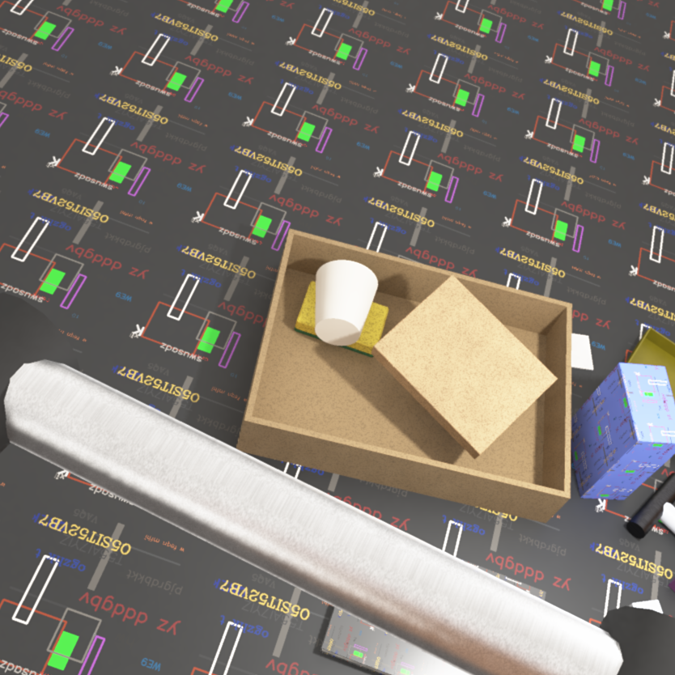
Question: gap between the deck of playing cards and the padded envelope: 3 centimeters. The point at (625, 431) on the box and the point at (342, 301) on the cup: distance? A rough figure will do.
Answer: 38 centimeters

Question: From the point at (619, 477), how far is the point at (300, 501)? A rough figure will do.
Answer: 71 centimeters

